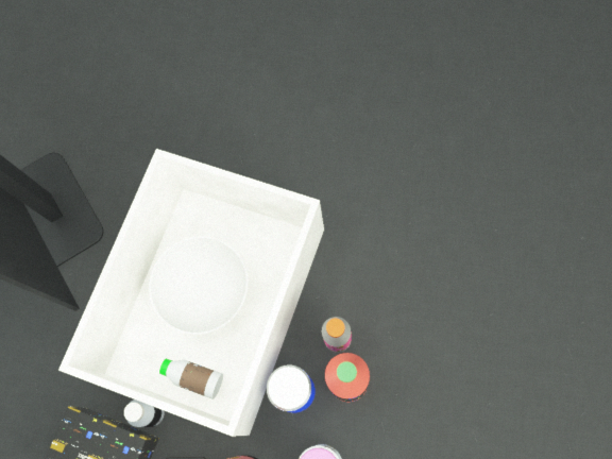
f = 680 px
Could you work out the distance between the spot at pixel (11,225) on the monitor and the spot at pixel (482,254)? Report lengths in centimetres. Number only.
81.7
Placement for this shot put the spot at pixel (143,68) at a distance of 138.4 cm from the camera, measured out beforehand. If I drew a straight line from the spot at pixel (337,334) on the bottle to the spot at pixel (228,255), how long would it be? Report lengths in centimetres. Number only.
27
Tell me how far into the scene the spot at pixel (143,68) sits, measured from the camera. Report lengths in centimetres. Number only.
138.4
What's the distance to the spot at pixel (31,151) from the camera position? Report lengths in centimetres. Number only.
134.9
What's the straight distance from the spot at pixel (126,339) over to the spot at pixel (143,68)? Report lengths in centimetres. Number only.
54.8
